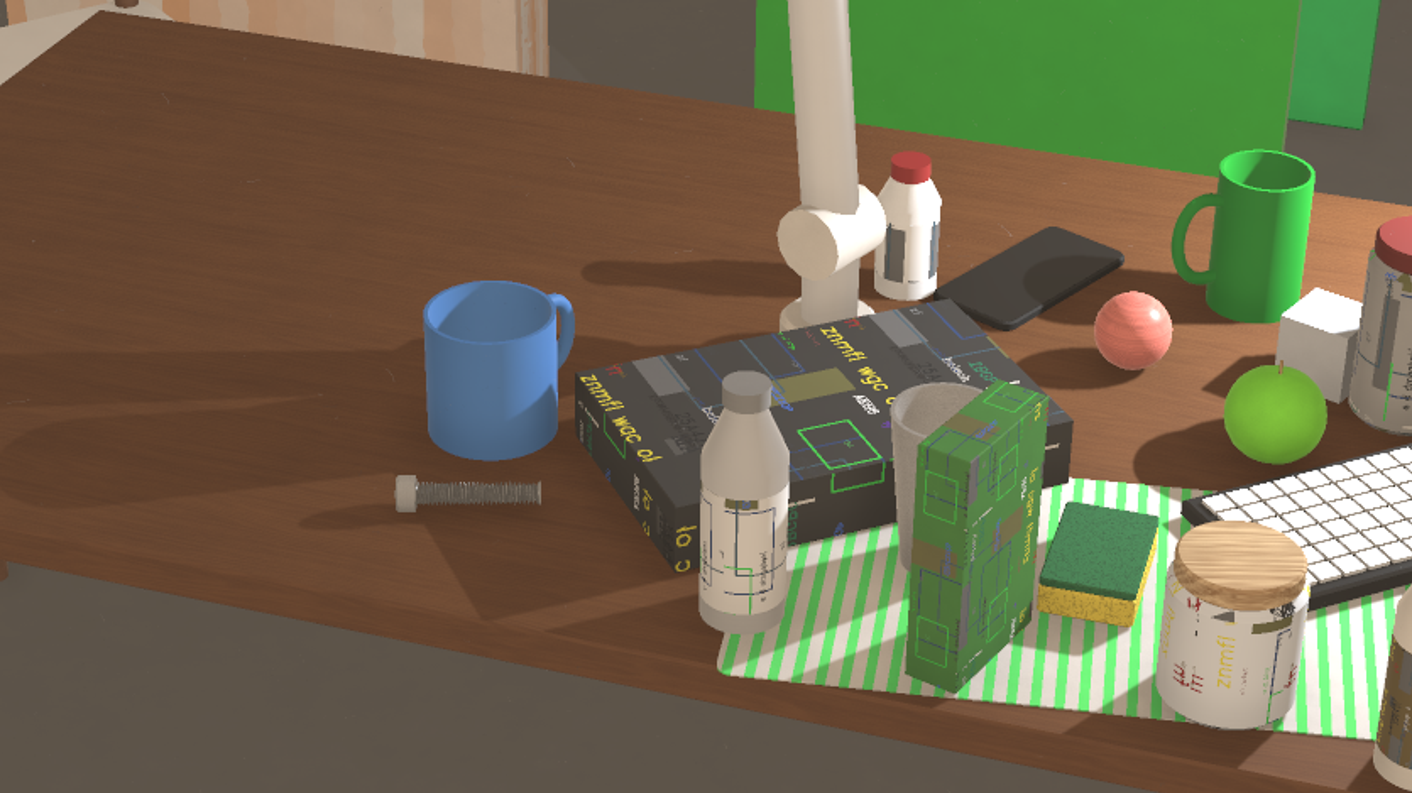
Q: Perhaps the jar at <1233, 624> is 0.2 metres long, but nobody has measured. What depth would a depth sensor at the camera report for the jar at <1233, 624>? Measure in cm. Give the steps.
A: True size ≈ 12.4 cm
Edges: (1218, 727), (1246, 521)
Size in pixels = √((1246 − 1218)² + (727 − 521)²) = 208 px
Focal length ≈ 2860 px
Depth = focal length × true size ÷ size in pixels = 2860 × 12.4 ÷ 208 = 170.5 cm
